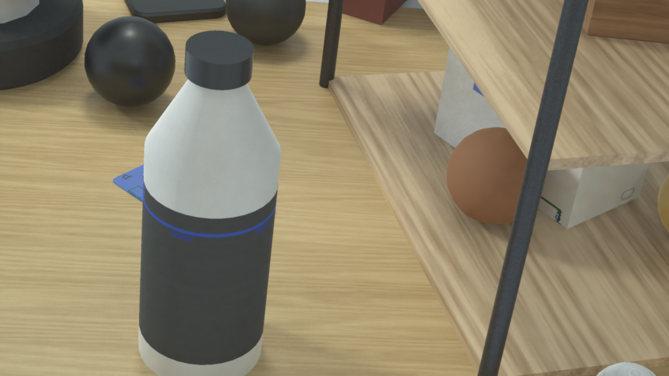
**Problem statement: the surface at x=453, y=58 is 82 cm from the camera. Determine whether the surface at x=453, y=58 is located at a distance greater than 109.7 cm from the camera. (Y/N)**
N.

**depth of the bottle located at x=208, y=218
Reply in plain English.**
The depth is 59.3 cm.

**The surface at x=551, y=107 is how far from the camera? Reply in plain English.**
The camera is 57.2 cm from the surface at x=551, y=107.

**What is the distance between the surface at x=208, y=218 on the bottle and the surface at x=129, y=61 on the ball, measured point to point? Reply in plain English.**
25.2 cm

